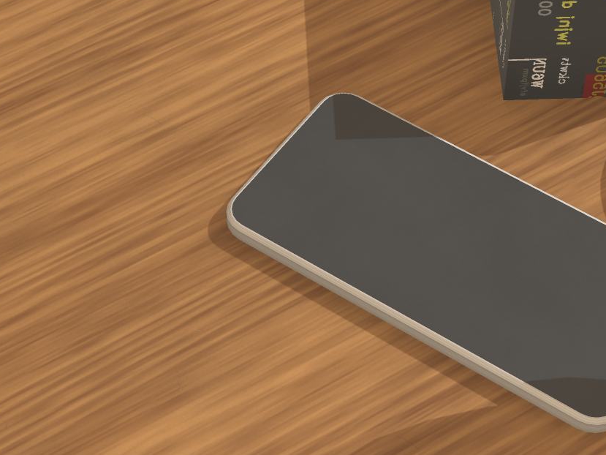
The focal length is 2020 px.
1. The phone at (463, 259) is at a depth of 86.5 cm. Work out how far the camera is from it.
86.5 cm
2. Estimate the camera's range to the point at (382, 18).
96.5 cm
